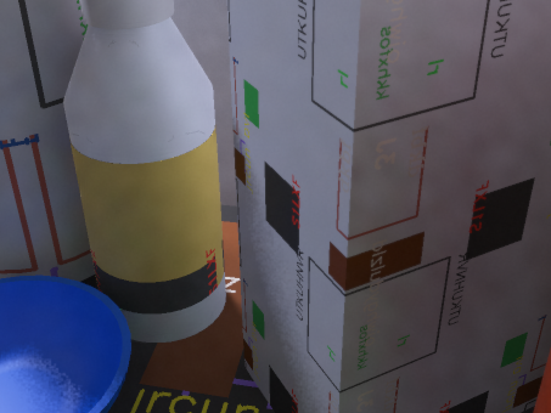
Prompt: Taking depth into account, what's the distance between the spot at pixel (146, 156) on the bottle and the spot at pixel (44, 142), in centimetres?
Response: 5.3 cm

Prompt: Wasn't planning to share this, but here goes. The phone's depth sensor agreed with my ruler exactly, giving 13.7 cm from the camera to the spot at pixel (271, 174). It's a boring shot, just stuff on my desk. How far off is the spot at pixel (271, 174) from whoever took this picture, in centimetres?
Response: 13.7 cm

